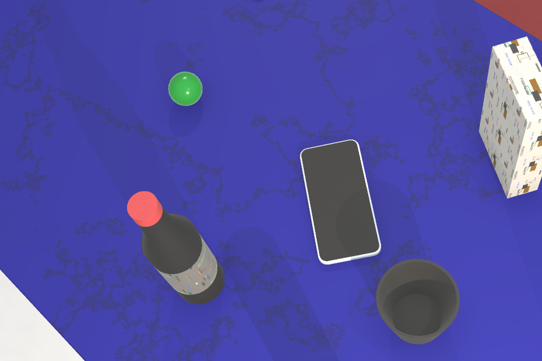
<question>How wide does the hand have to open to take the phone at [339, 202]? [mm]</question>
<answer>Close to 75mm.</answer>
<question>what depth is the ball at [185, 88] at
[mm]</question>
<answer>It's roughly 1028mm from the lens.</answer>
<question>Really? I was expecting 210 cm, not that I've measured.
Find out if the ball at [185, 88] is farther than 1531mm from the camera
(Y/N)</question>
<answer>N.</answer>
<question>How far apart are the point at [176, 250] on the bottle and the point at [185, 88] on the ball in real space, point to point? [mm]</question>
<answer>About 292mm, straight-line.</answer>
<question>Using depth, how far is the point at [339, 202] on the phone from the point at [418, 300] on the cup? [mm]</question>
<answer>The distance is about 151mm.</answer>
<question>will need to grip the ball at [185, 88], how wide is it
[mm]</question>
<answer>It measures about 44mm.</answer>
